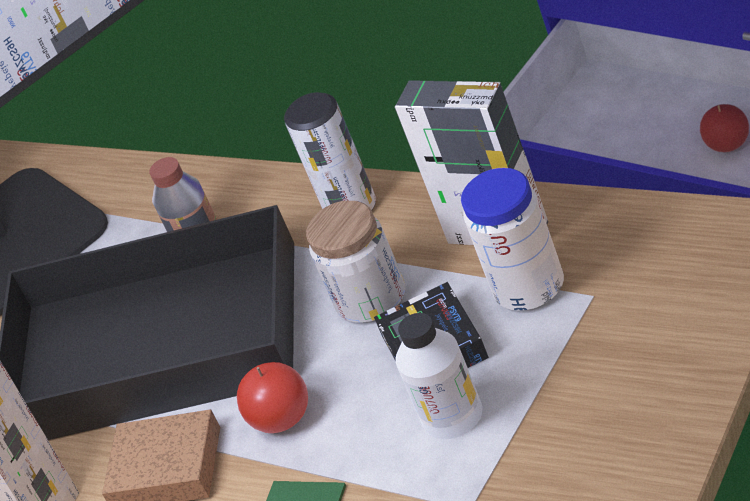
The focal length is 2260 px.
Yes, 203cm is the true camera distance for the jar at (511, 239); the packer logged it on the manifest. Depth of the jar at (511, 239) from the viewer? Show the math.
Depth = 203.0 cm (as stated)
There's nothing to calculate: the depth is 203.0 cm.
